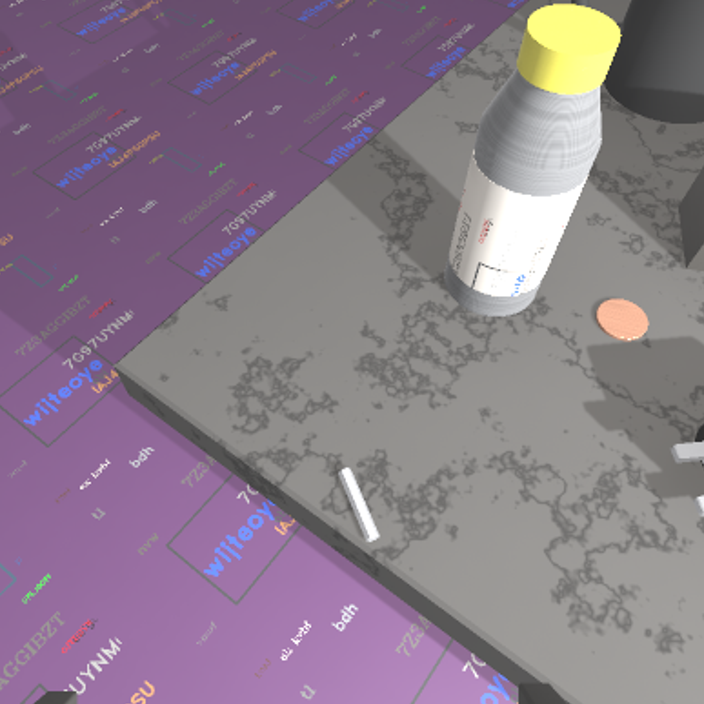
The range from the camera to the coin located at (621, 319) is 298 millimetres.
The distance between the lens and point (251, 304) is 298 millimetres.
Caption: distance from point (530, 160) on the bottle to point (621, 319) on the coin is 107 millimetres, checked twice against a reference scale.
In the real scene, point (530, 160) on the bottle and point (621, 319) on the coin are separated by 107 millimetres, point to point.
